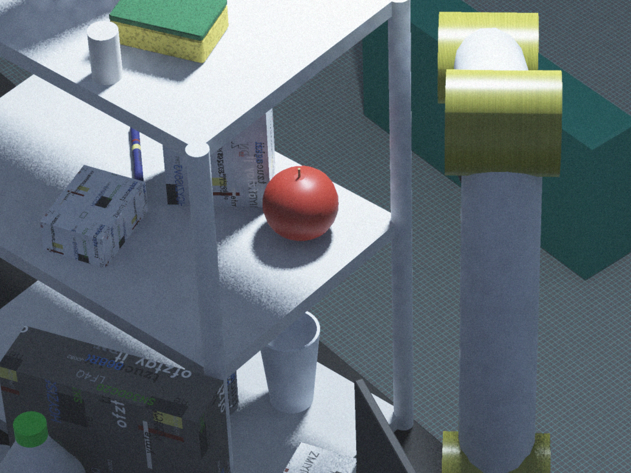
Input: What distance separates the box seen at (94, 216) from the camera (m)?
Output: 2.5
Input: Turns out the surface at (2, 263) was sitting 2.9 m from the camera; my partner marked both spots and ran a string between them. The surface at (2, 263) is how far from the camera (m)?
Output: 2.9
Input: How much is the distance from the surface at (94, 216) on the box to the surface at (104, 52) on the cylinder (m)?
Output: 0.3
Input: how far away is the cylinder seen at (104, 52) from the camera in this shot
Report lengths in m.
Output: 2.2
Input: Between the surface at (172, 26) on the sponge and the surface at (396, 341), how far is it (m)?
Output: 0.5
